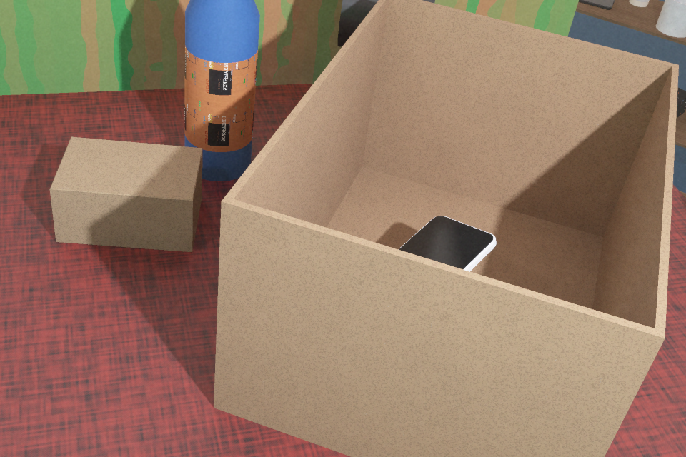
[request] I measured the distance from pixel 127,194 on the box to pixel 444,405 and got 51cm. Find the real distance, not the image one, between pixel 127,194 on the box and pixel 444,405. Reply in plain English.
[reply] It comes to 51cm.
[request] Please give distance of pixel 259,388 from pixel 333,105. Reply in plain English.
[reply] Straight line: 36.1cm.
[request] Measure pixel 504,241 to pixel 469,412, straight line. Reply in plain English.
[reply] It comes to 46.8cm.
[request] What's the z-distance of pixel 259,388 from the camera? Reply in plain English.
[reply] It's 93cm away.
